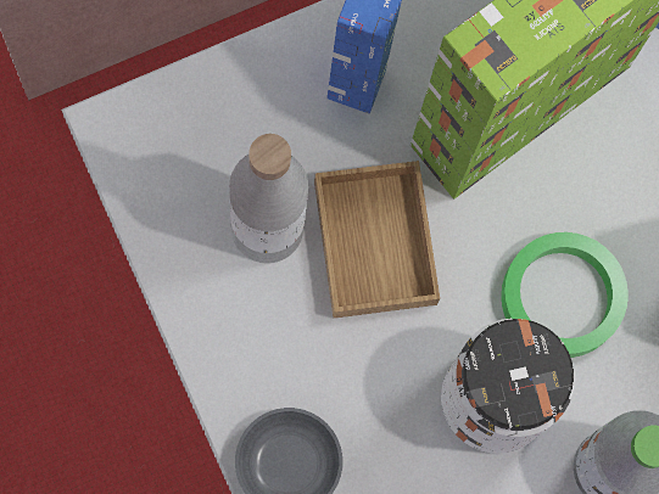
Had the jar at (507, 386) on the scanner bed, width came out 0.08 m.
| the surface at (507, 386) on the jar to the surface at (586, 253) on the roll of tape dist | 0.17 m |
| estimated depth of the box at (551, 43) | 1.17 m |
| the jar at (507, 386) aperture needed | 0.08 m |
